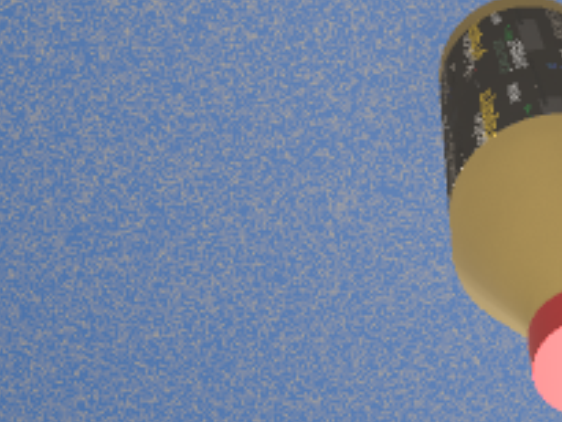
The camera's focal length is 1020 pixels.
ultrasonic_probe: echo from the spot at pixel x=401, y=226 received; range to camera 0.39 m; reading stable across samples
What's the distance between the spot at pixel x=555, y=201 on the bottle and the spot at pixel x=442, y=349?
0.19 m
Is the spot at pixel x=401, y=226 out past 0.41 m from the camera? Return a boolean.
False
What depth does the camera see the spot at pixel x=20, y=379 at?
0.45 m
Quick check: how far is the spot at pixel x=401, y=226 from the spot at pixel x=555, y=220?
0.16 m
